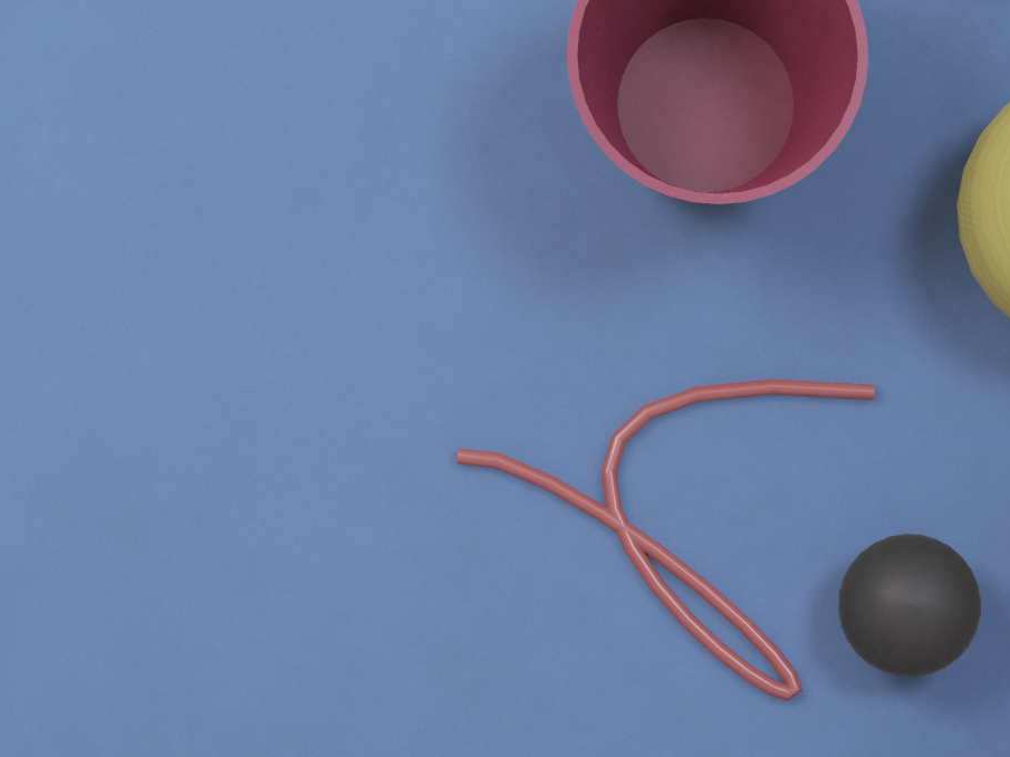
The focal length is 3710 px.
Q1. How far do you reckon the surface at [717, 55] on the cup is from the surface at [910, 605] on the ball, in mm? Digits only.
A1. 184

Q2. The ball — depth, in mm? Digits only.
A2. 1093

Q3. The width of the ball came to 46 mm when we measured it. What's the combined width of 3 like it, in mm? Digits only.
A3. 138

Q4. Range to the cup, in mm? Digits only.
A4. 1263

